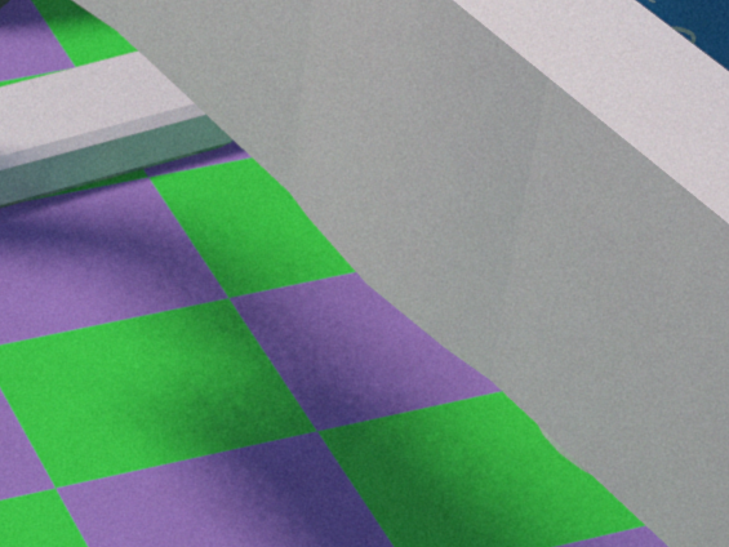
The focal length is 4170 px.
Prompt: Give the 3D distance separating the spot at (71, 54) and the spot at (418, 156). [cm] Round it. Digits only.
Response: 34

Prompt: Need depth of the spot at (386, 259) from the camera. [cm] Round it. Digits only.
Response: 58

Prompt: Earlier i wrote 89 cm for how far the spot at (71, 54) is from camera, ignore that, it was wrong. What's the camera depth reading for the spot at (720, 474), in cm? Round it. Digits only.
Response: 52

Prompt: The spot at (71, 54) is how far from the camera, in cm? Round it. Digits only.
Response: 90

